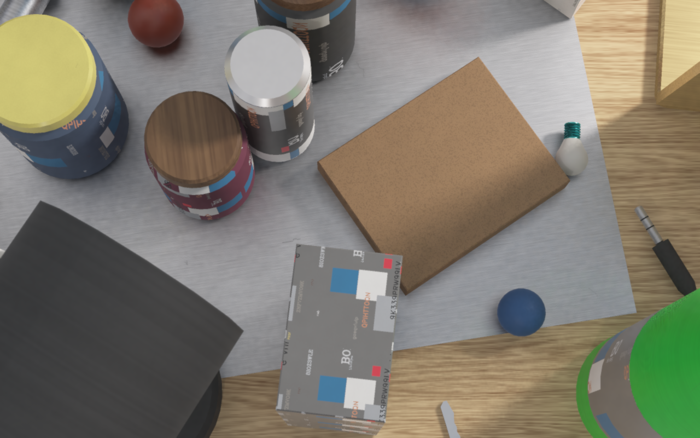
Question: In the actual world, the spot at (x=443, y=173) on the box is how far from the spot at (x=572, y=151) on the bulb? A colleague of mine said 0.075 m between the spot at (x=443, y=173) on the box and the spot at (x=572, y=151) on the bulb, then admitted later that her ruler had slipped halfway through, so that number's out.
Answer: roughly 0.092 m

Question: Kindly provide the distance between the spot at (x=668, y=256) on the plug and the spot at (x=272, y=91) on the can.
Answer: roughly 0.306 m

